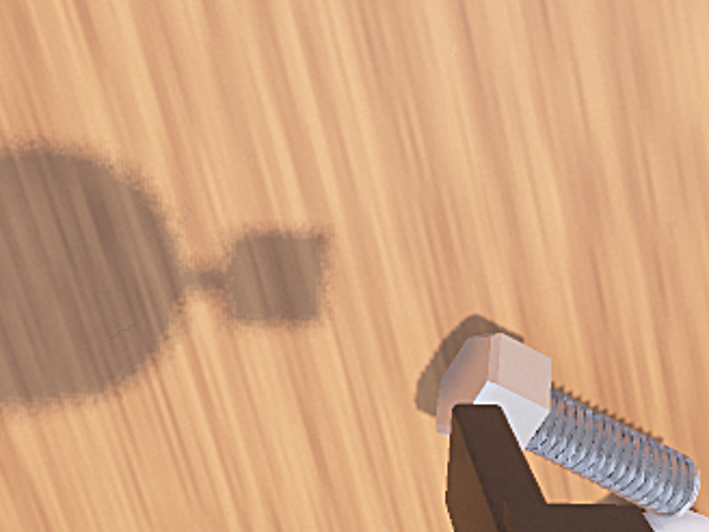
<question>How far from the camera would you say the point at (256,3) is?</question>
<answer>25 cm.</answer>
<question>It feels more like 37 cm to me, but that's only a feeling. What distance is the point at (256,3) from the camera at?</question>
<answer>25 cm.</answer>
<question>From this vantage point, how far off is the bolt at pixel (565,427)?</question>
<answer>28 cm.</answer>
